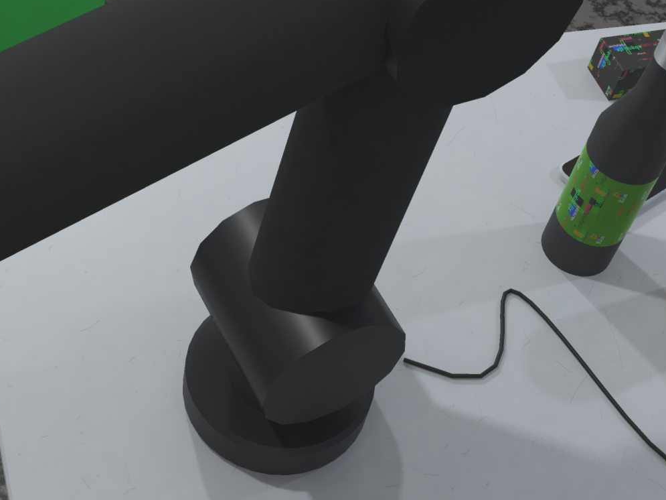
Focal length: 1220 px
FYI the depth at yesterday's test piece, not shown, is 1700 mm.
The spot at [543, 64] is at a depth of 1146 mm.
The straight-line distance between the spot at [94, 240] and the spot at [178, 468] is 204 mm.
